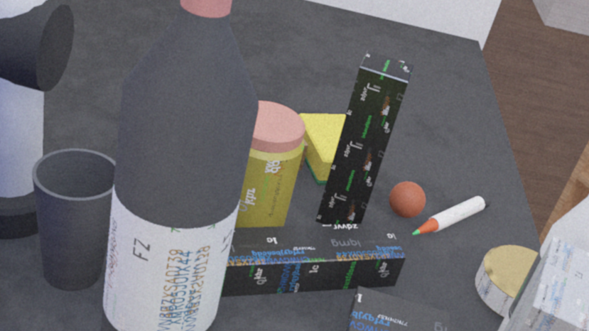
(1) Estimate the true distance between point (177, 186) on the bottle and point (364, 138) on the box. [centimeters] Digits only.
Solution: 28
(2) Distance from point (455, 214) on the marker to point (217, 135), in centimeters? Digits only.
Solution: 42.9
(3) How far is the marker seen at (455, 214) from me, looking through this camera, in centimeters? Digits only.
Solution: 82.9
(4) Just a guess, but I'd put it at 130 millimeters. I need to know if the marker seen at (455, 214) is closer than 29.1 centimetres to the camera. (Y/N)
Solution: N
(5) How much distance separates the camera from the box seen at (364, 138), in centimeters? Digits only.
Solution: 72.6
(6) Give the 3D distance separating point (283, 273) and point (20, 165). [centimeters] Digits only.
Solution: 24.5
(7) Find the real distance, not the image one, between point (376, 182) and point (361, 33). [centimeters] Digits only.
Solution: 40.3
